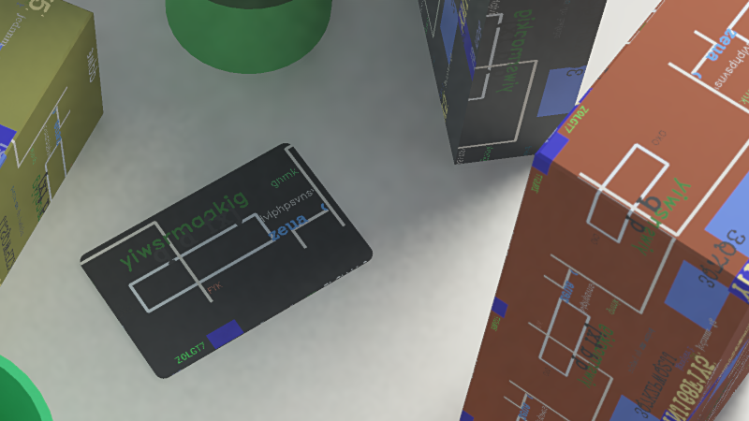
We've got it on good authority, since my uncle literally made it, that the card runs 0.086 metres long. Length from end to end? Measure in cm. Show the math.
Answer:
Actual span = 8.6 cm (your figure)
So the length is 8.6 cm.
